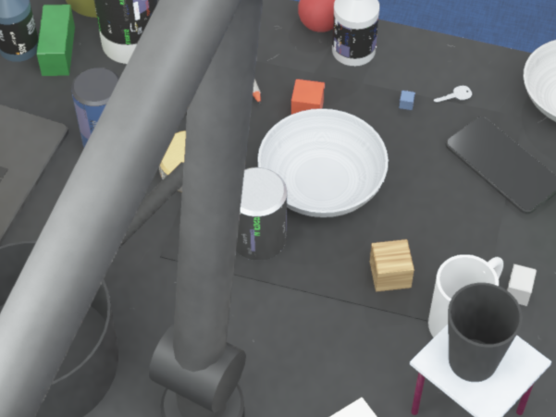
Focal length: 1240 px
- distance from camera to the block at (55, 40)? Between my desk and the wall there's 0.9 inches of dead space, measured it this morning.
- Estimated at 69.1 inches.
